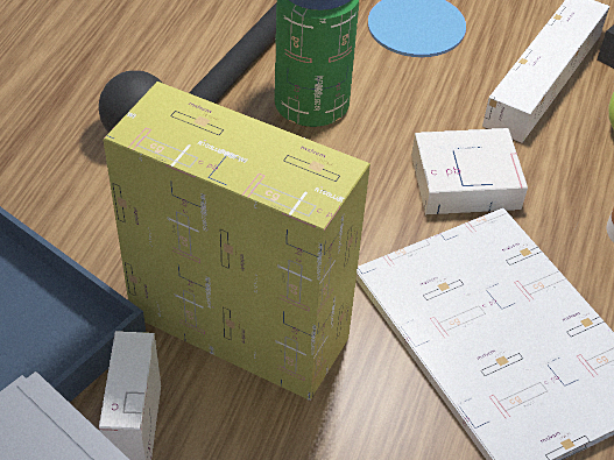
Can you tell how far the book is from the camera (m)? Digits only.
0.795
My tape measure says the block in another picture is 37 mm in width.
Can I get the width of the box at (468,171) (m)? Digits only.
0.089
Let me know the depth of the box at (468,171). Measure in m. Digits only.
0.884
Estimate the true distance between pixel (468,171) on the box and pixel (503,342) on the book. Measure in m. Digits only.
0.166
